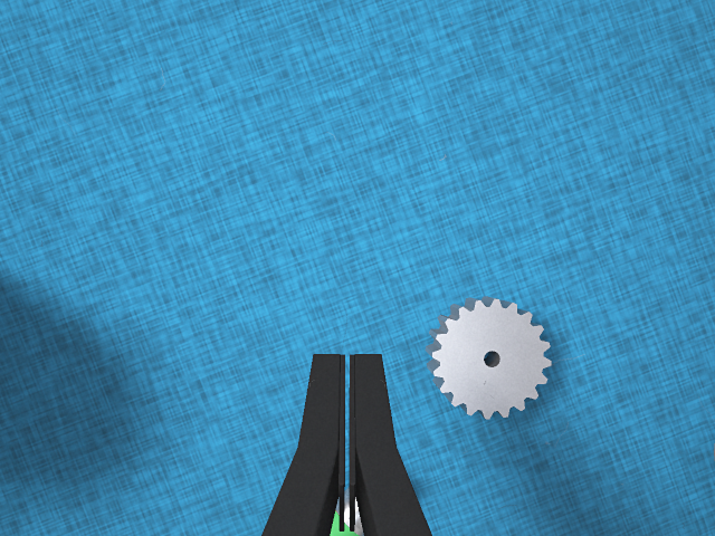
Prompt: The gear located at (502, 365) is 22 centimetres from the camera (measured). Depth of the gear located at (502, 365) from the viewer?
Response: It's 22 centimetres away.

